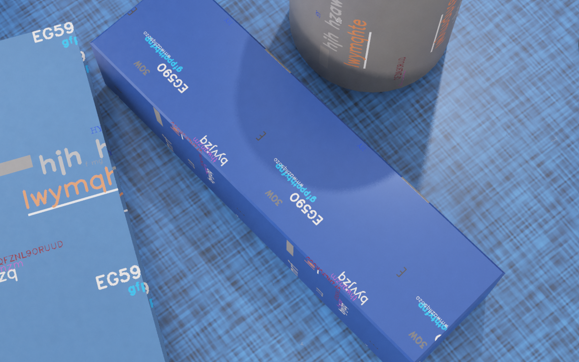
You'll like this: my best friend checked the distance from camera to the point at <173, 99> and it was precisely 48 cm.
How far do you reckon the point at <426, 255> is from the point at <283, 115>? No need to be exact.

9 cm.

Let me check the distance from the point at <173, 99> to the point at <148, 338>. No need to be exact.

11 cm.

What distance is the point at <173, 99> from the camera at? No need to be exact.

48 cm.

